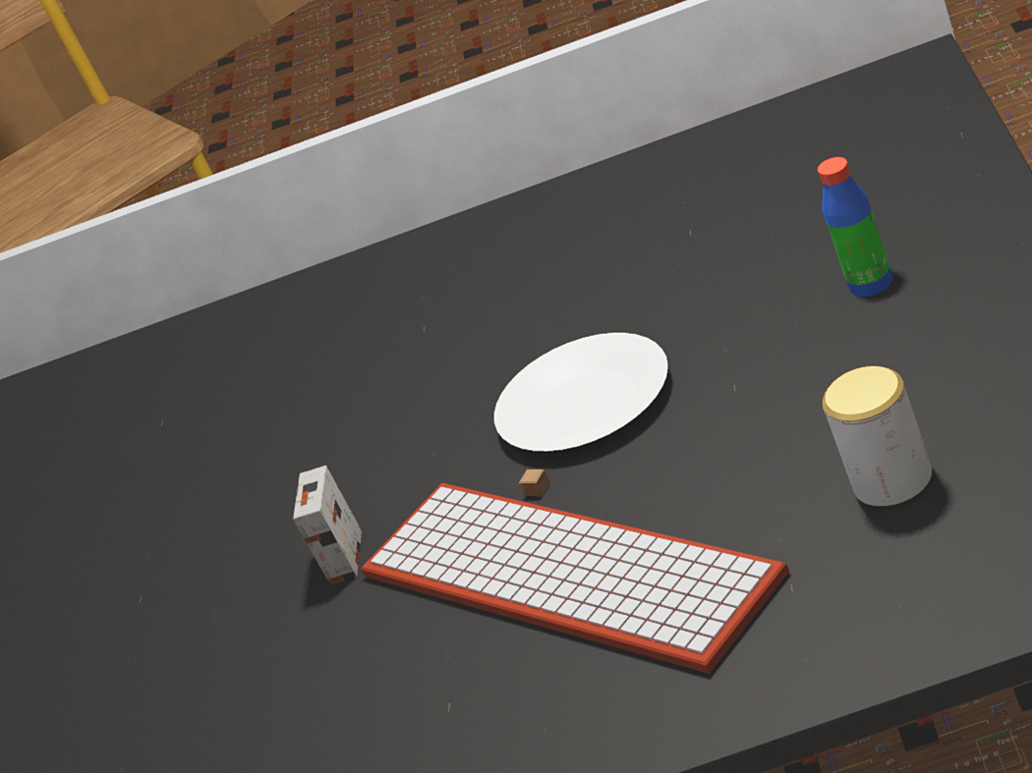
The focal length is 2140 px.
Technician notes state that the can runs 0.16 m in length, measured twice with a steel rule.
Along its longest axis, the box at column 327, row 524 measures 0.15 m.
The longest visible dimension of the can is 0.16 m.
